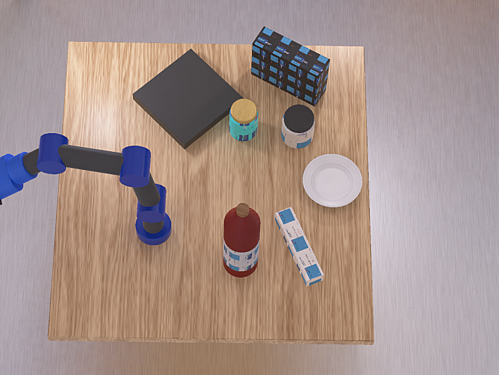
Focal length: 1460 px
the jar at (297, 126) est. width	0.3 feet
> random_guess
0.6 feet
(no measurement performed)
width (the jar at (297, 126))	0.3 feet
